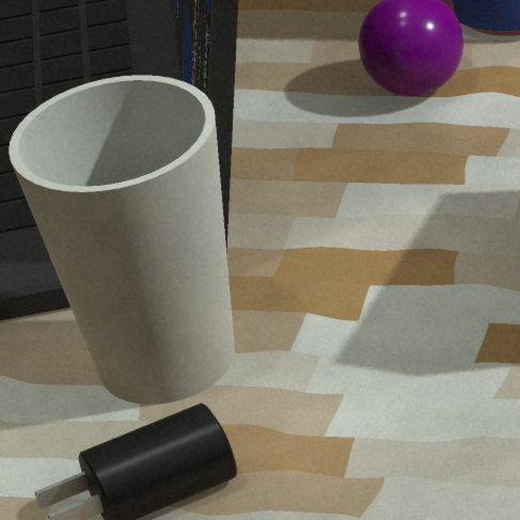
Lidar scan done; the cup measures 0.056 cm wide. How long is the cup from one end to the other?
0.106 m
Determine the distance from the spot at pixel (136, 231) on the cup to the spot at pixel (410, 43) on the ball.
0.189 m
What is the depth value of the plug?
0.783 m
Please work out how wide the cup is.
Roughly 0.056 m. The 0.056 cm figure must have the wrong number or unit.
